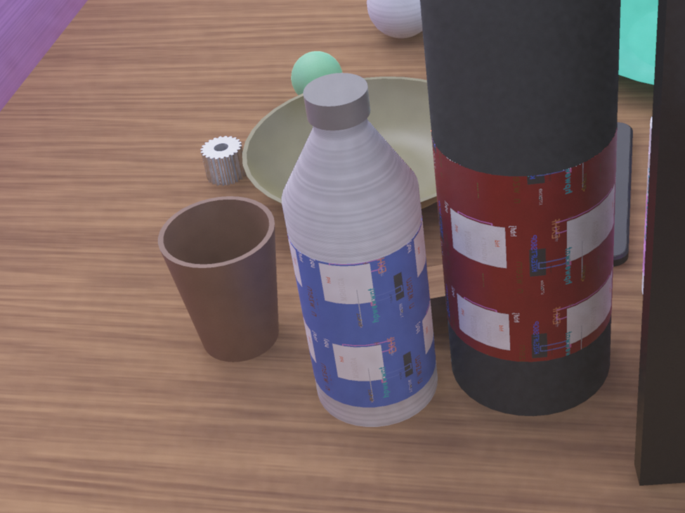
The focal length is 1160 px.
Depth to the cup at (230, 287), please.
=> 25 inches
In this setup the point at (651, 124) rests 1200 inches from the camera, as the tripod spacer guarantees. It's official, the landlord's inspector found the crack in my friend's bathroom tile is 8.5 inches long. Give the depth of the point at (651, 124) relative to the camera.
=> About 24.3 inches, going by the photo. Is 1200 inches a typo?
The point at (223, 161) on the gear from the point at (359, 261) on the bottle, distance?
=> 11.2 inches
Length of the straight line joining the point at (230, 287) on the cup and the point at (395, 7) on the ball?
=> 15 inches
